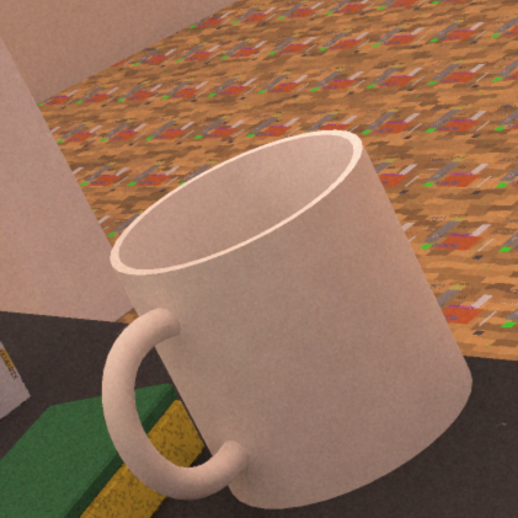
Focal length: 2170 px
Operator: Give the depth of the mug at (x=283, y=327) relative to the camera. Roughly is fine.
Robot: Roughly 66 cm
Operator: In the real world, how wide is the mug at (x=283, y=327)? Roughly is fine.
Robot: Roughly 11 cm
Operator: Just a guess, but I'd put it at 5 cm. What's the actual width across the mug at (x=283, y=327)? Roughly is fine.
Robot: Roughly 11 cm
